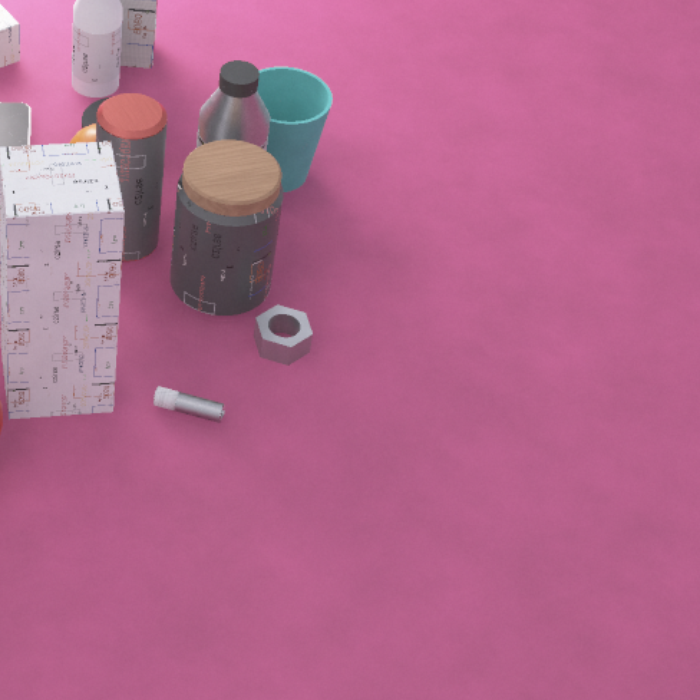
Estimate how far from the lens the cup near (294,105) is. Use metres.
It's 1.41 m away.
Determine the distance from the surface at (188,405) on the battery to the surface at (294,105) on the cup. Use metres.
Straight line: 0.32 m.
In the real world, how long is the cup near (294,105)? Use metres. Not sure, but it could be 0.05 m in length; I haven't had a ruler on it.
Roughly 0.09 m at its longest.
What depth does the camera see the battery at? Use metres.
Depth: 1.22 m.
